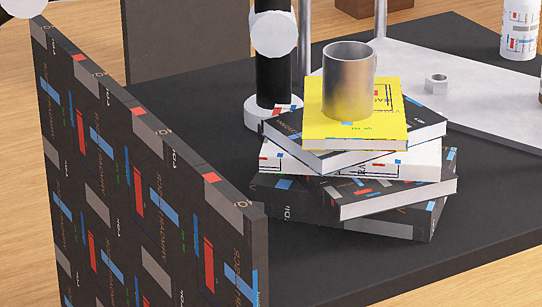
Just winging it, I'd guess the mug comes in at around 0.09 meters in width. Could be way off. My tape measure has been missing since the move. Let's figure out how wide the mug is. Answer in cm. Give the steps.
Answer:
Depth ≈ 146.9 cm
Edges: (322, 80), (373, 82)
Span in the image = √((373 − 322)² + (82 − 80)²) = 51 px
Focal length ≈ 1170 px
Real span = depth × span in the image / focal length = 146.9 × 51 / 1170 = 6.4 cm
